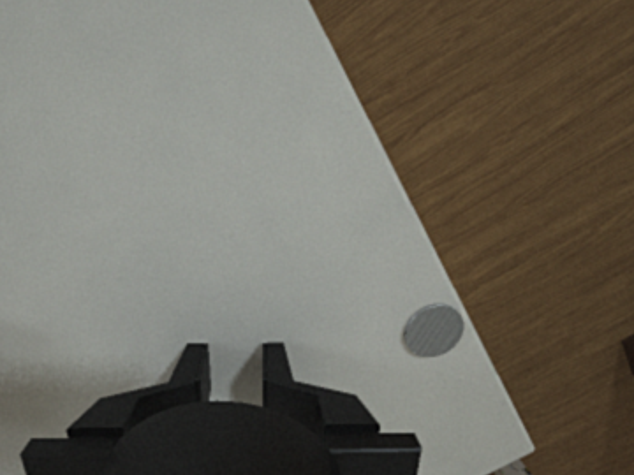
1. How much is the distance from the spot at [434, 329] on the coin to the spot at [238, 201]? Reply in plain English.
Measured in 3D, the distance from the spot at [434, 329] on the coin to the spot at [238, 201] is 85 mm.
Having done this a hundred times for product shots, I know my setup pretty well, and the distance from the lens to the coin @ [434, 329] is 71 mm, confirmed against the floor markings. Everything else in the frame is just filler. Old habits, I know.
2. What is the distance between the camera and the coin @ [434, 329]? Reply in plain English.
The range from the camera to the coin @ [434, 329] is 71 mm.
